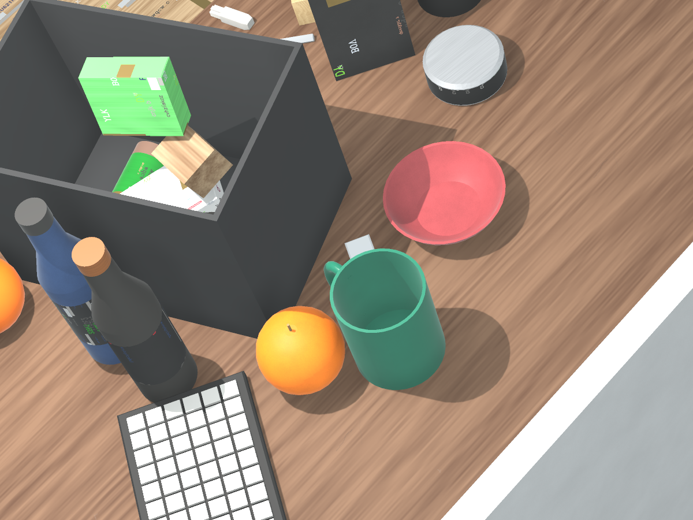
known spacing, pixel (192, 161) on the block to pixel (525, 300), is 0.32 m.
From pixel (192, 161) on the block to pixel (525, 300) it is 0.32 m.
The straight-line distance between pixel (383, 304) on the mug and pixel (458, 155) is 0.17 m.
